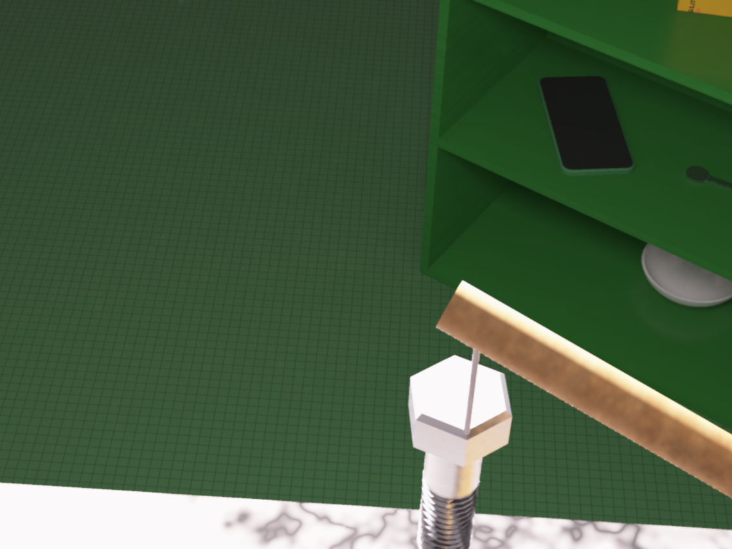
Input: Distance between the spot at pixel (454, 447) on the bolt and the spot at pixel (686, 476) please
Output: 1070mm
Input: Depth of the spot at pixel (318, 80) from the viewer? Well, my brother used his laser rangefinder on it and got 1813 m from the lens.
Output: About 1813mm, going by the photo. Is 1813 m a typo?
